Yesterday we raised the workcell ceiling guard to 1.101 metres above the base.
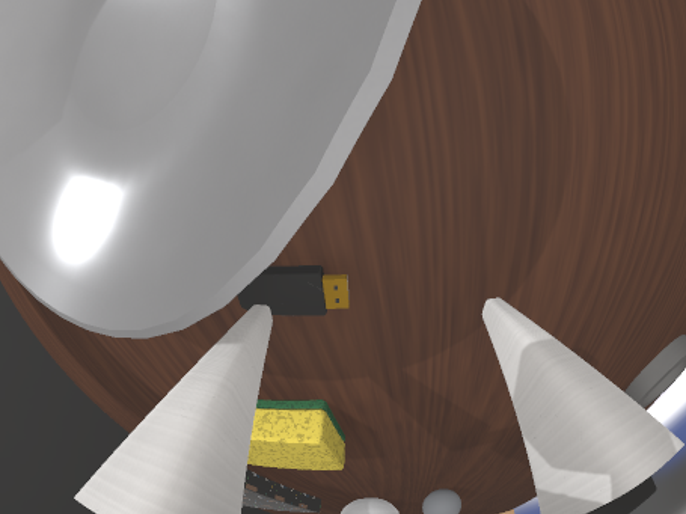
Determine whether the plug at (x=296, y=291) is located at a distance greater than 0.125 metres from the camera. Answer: nope
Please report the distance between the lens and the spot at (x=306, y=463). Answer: Close to 0.155 metres.
